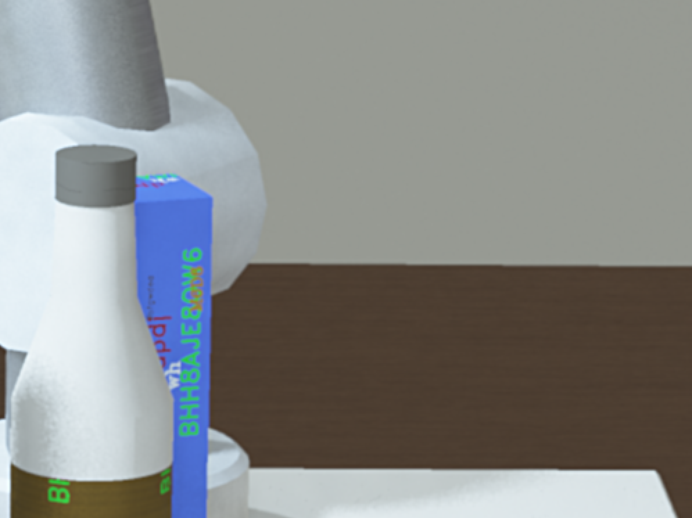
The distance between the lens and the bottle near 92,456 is 2.28 m.
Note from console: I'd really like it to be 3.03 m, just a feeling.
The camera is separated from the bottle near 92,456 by 2.28 m.
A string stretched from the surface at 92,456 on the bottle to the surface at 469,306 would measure 4.64 m.
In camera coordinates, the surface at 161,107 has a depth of 2.58 m.
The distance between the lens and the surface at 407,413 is 6.47 m.
